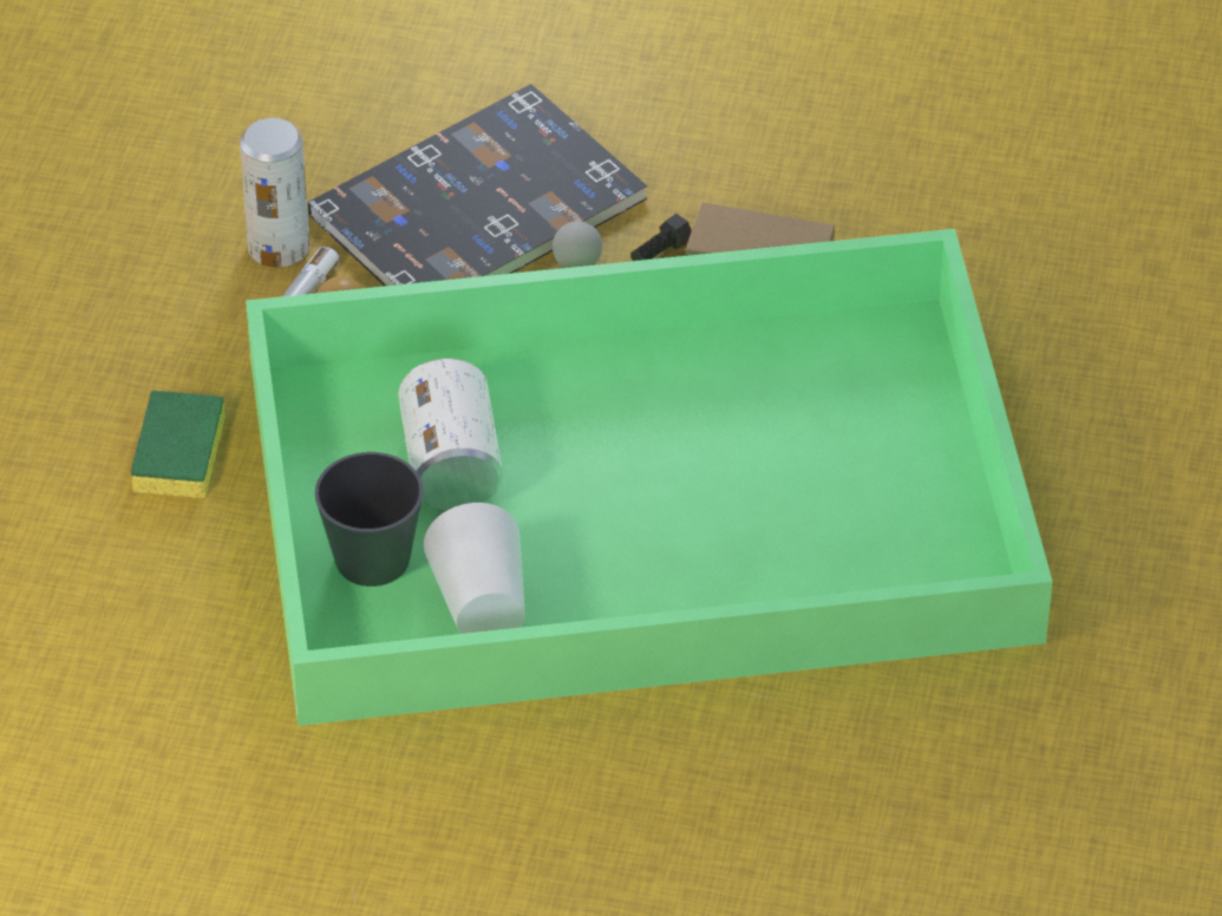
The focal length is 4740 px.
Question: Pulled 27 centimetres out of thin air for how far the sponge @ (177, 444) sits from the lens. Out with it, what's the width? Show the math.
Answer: Distance ~ 390.1 cm
Edge pixels: (139, 434), (215, 452)
Apparent size = sqrt((215 - 139)**2 + (452 - 434)**2) = 78 px
True size = distance * apparent size / focal length = 390.1 * 78 / 4740 = 6.4 cm
